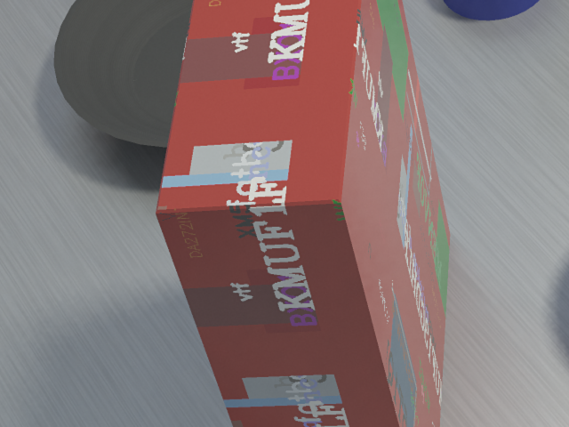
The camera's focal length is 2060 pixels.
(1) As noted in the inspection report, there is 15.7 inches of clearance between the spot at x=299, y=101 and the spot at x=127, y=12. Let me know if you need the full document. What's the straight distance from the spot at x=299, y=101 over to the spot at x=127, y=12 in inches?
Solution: 15.7 inches
